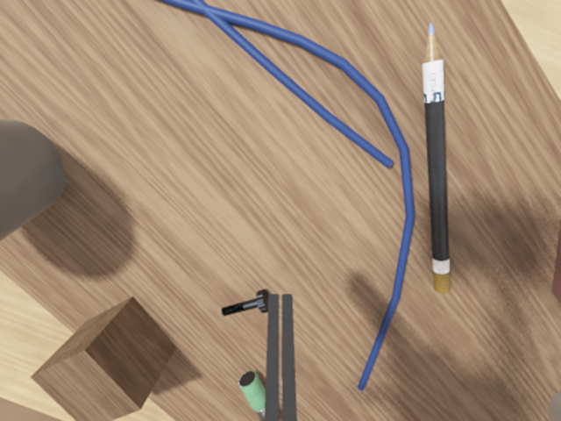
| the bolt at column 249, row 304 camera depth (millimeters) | 211 |
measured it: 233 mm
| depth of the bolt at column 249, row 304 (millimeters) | 233 |
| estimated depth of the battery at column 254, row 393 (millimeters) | 259 |
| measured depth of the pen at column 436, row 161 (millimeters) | 181 |
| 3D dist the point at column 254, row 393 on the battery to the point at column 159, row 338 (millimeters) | 86 |
